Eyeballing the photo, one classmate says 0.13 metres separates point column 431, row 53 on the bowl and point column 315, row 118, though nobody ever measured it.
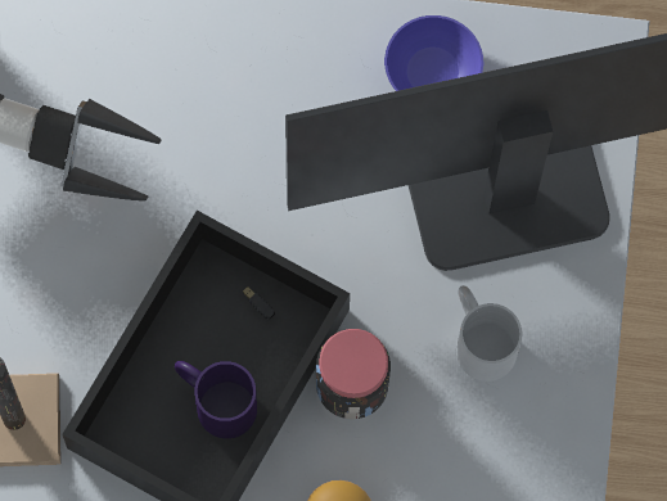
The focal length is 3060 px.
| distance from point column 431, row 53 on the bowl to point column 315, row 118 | 0.49 metres |
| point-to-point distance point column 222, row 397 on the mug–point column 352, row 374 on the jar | 0.18 metres |
